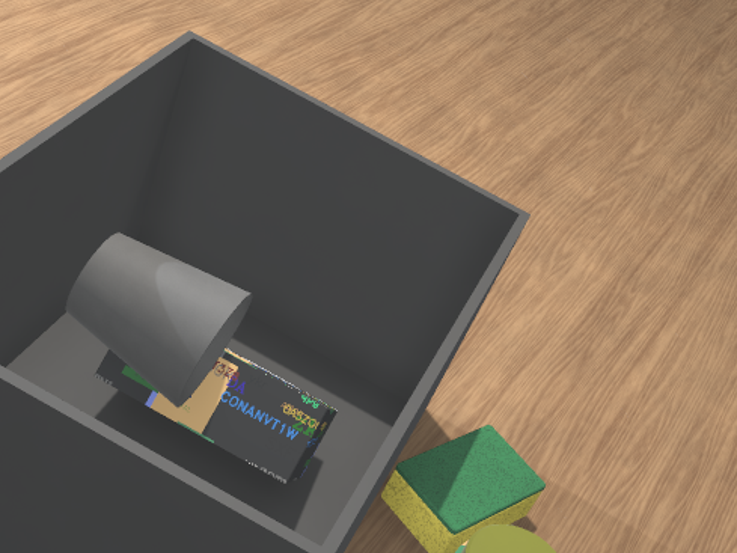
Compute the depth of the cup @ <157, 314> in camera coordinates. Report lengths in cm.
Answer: 77.5 cm from the camera.
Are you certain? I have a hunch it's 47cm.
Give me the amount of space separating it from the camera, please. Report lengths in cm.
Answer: 77.5 cm from the camera.
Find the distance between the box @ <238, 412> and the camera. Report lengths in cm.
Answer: Roughly 85.2 cm from the viewpoint.
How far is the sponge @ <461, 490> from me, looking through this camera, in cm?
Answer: About 93.2 cm.
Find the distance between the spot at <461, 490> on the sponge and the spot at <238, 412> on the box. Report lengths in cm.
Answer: 19.6 cm
